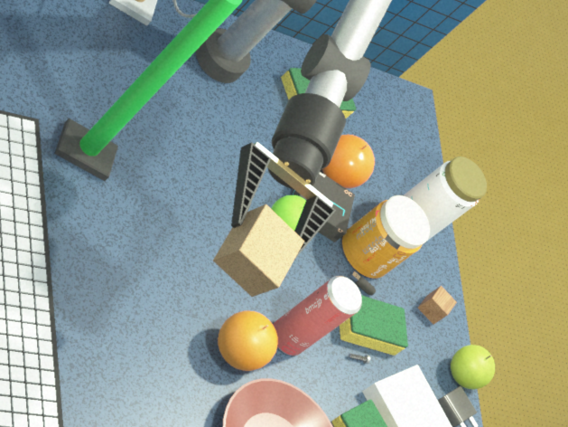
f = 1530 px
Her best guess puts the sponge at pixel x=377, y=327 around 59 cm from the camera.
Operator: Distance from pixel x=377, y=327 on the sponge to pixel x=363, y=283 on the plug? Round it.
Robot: Taking depth into account, pixel x=363, y=283 on the plug and pixel x=377, y=327 on the sponge are 8 cm apart.
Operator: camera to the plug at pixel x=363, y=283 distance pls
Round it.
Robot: The plug at pixel x=363, y=283 is at a depth of 212 cm.
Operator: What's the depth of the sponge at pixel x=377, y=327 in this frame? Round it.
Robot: The depth at the sponge at pixel x=377, y=327 is 206 cm.
